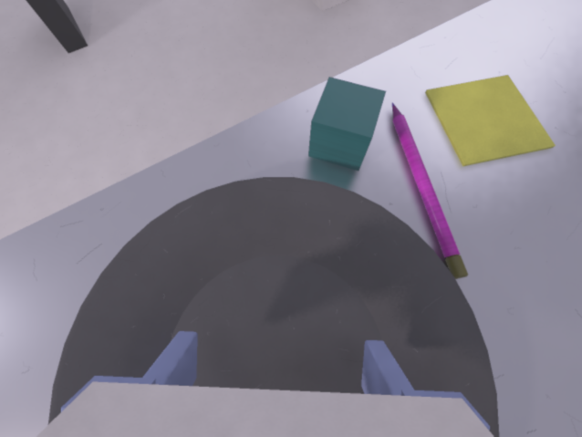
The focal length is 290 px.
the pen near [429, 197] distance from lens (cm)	19
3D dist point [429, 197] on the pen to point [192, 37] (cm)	163.1
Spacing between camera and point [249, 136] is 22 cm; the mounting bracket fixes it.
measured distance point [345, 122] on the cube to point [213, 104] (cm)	126.3
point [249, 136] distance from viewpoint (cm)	22
